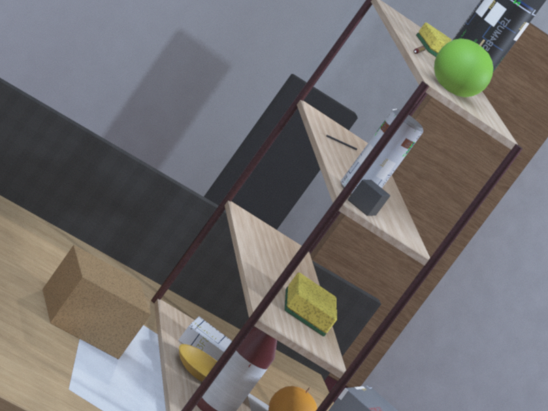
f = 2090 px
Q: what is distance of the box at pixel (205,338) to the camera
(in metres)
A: Roughly 3.28 m.
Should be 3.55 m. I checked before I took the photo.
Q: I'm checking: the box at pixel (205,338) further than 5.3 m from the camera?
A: No.
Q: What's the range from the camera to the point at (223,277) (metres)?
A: Roughly 3.82 m.
